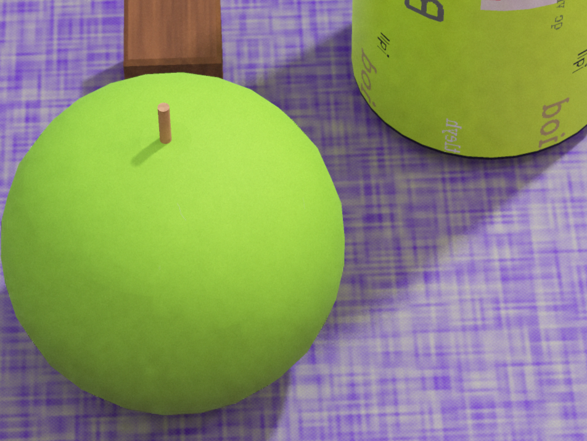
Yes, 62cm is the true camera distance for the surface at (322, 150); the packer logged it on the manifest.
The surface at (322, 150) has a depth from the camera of 62cm.
